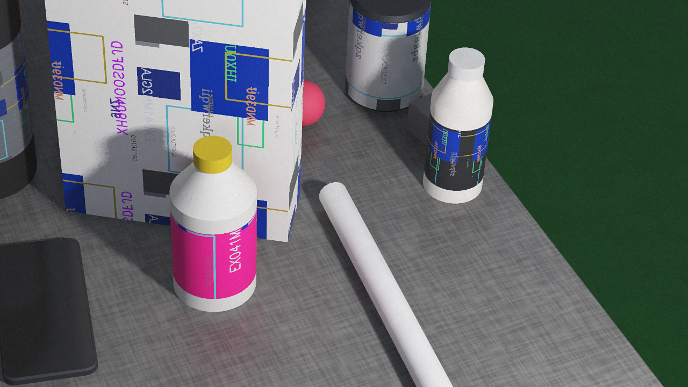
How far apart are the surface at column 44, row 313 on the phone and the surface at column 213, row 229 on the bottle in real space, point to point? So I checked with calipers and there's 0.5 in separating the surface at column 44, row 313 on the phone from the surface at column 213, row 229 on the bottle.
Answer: It looks closer to 0.5 feet, so I'd double-check that 0.5 in.
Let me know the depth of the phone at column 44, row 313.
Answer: Approx. 4.2 feet.
